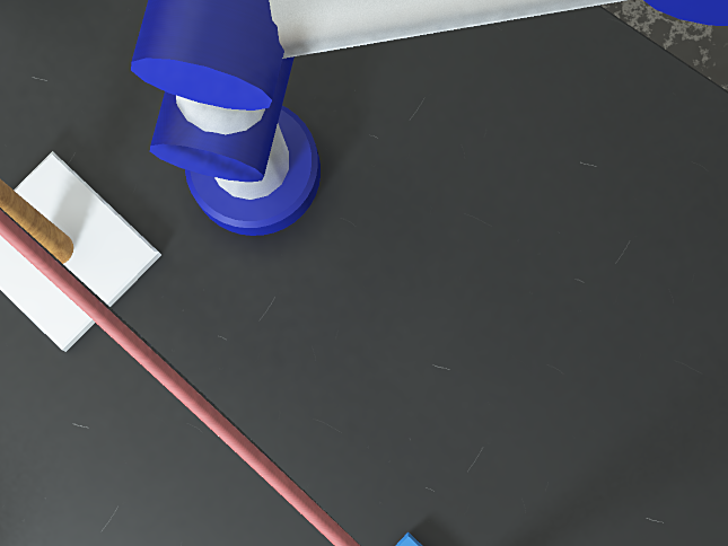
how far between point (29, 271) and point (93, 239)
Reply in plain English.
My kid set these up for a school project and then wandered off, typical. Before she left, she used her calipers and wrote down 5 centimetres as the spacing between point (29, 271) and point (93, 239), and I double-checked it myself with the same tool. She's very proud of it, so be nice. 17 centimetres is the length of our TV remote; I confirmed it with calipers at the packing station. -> Using the given value, 5 centimetres.
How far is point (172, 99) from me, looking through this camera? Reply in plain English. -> The depth is 93.3 centimetres.
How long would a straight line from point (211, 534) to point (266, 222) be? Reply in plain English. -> 22.2 centimetres
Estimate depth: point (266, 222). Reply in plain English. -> 109.4 centimetres.
